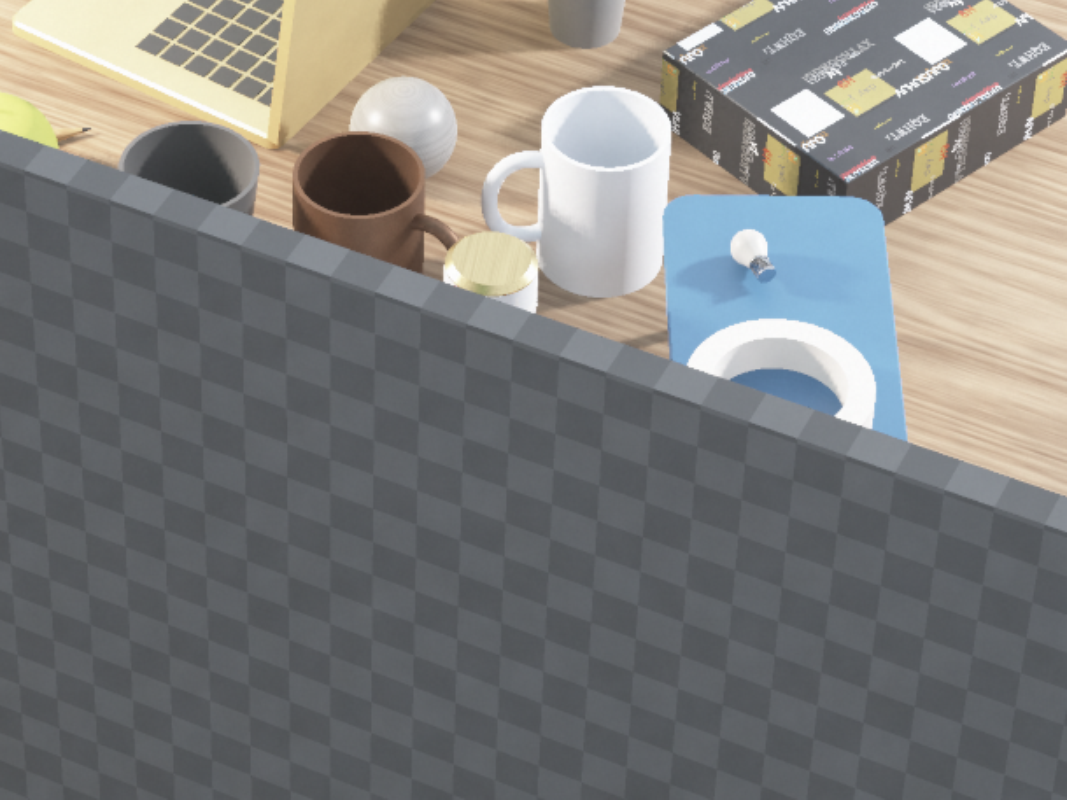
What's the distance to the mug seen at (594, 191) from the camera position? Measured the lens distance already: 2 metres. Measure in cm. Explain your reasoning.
Depth ≈ 200.0 cm (from the question)
There's nothing to calculate: the depth is 200.0 cm.
